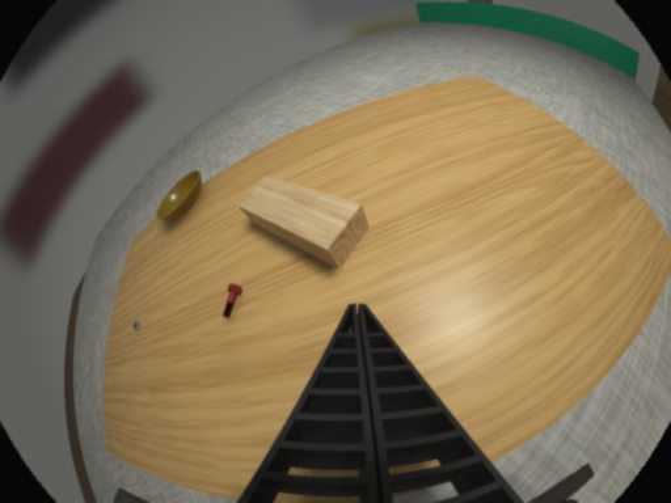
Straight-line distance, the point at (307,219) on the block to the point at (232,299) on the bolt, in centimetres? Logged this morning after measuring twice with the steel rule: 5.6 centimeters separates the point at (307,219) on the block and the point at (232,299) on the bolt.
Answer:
5.6
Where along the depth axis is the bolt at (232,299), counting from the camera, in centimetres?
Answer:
11
